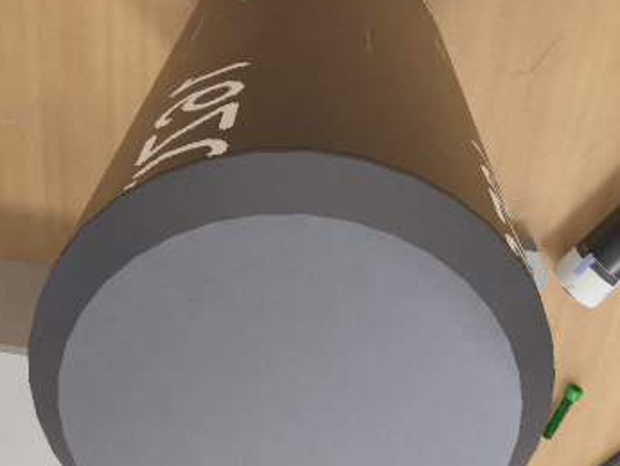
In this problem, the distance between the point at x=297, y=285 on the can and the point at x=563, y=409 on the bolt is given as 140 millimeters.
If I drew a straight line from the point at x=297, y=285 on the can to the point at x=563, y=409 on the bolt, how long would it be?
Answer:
140 millimeters
